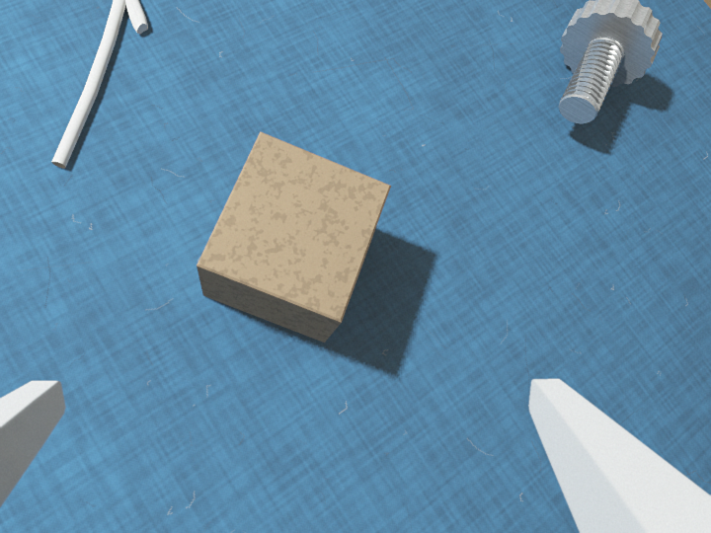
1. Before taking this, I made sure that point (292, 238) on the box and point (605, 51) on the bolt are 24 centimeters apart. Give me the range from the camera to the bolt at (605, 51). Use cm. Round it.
36
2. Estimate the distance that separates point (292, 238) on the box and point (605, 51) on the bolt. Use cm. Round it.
24
